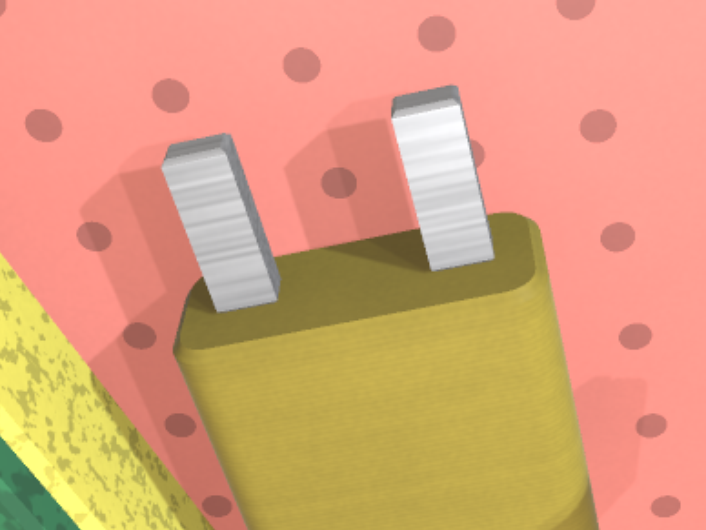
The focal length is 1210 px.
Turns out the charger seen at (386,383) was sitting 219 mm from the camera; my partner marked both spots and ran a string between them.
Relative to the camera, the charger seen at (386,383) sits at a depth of 219 mm.
